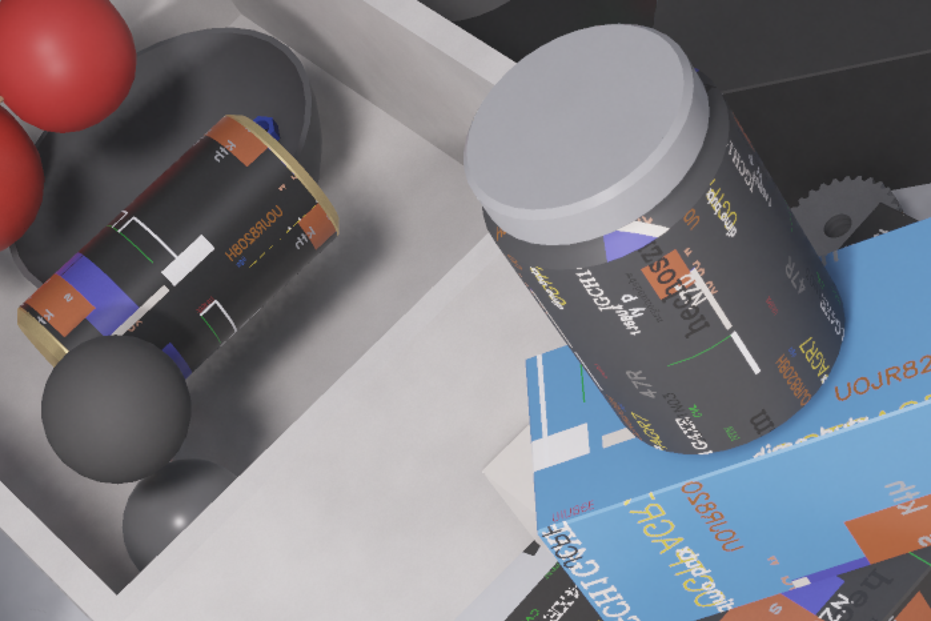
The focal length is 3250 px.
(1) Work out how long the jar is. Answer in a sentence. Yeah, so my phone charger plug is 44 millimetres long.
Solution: The longest visible dimension of the jar is 128 millimetres.
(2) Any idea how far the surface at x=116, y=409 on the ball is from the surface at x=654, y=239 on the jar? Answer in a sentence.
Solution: The surface at x=116, y=409 on the ball and the surface at x=654, y=239 on the jar are 389 millimetres apart.
